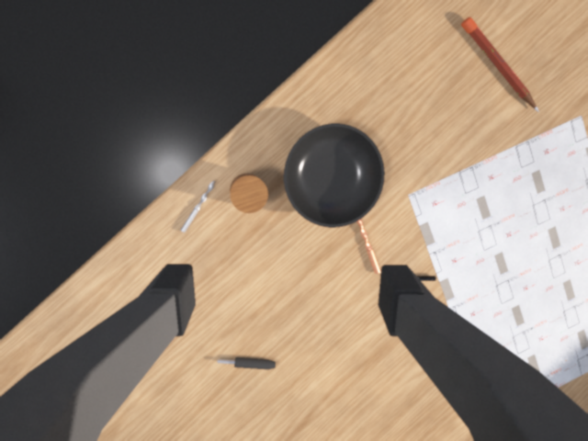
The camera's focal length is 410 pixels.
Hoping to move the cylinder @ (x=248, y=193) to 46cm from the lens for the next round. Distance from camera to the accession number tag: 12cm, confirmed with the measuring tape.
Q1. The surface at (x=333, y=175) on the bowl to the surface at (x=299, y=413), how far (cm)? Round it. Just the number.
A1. 26

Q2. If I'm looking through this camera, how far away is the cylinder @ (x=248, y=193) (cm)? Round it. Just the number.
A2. 35

